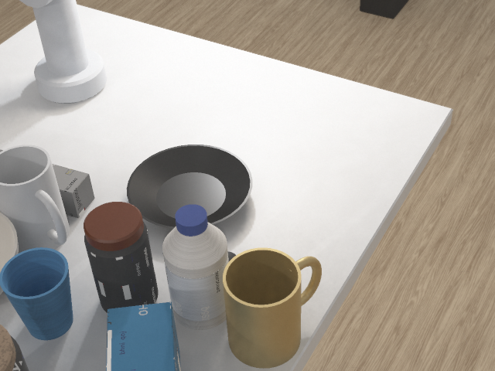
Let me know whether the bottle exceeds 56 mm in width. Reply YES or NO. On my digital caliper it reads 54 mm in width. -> NO.
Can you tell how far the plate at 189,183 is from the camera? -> 887 mm.
